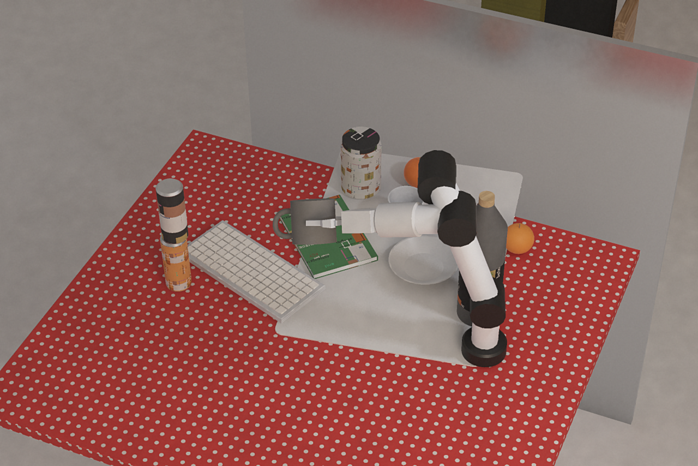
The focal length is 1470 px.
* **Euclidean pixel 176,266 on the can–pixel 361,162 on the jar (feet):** 1.5
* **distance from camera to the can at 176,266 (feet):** 9.7
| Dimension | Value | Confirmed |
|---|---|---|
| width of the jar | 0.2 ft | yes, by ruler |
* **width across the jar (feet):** 0.2
